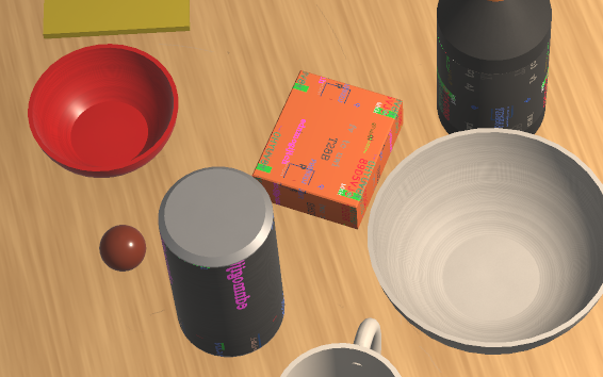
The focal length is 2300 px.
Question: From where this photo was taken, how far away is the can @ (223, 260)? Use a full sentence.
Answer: The distance between the lens and the can @ (223, 260) is 1.29 m.

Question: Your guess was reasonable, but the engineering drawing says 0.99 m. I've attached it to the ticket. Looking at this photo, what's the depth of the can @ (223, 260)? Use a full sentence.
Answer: The camera sees the can @ (223, 260) at a depth of 0.99 m.

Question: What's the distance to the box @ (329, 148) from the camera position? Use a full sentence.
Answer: The box @ (329, 148) sits 1.1 m from the camera.

